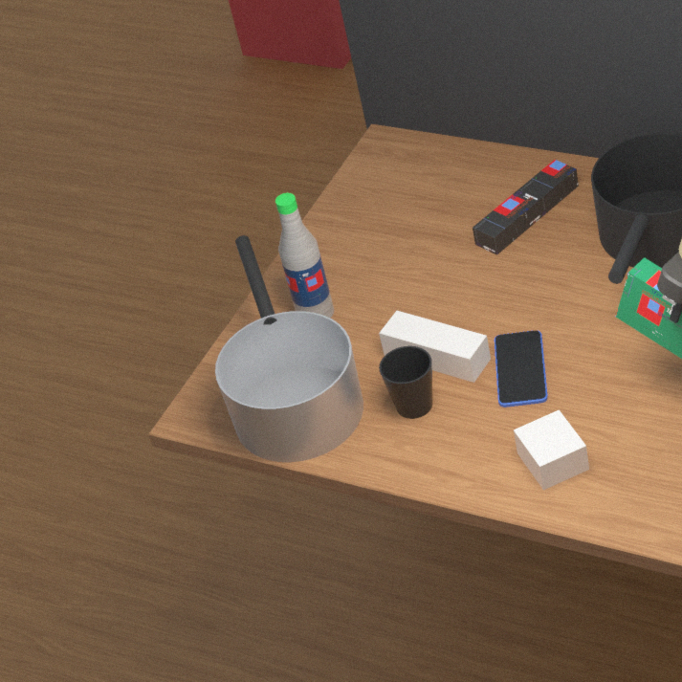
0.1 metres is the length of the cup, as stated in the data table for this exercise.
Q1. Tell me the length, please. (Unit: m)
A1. 0.1

